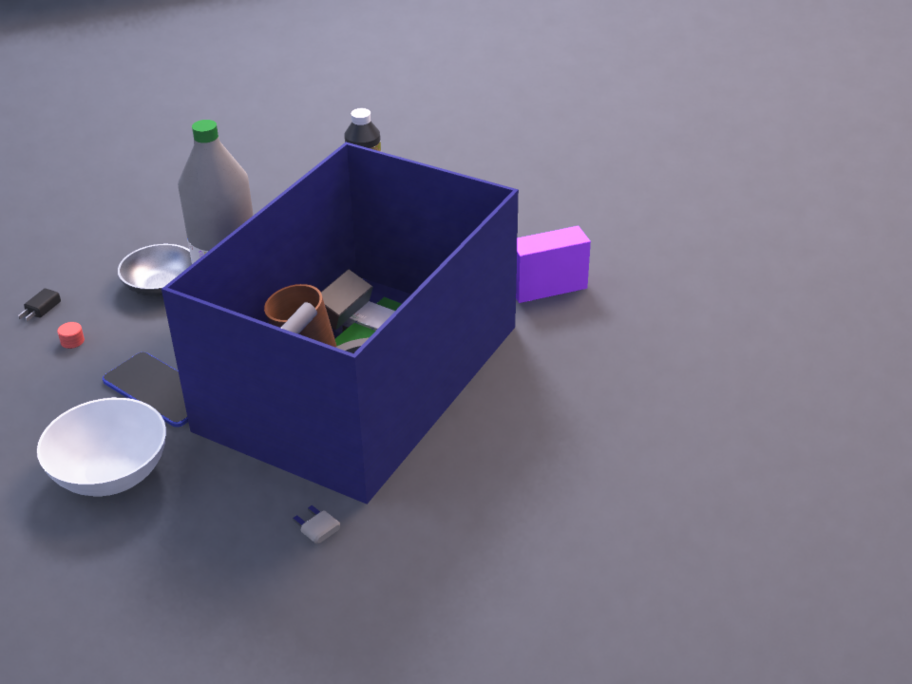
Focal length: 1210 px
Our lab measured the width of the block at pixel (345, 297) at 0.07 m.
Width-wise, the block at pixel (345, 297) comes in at 0.07 m.
